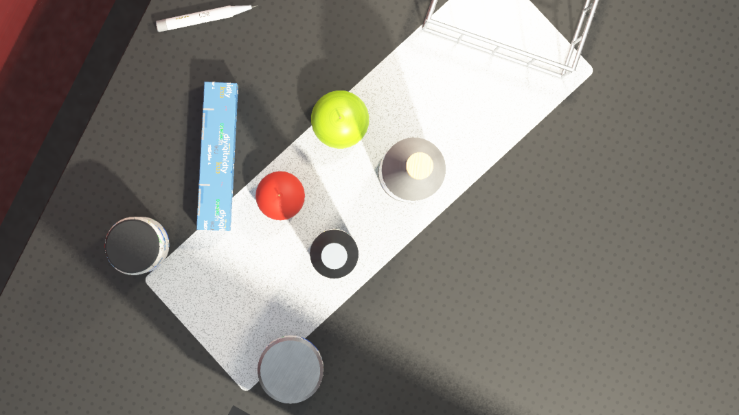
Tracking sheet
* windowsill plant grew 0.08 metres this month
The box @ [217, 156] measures 0.04 metres across.
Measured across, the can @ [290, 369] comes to 0.08 metres.
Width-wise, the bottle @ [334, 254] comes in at 0.06 metres.
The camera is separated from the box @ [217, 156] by 1.96 metres.
